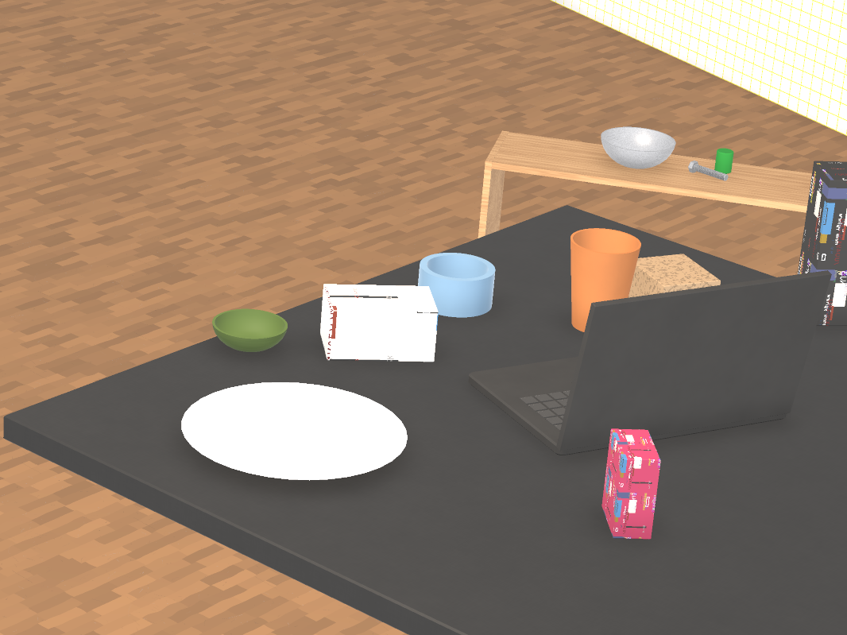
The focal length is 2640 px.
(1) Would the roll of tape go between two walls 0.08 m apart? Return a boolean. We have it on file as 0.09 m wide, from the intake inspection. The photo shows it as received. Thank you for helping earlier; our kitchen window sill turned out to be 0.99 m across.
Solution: False
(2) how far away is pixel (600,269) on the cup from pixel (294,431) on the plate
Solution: 0.48 m
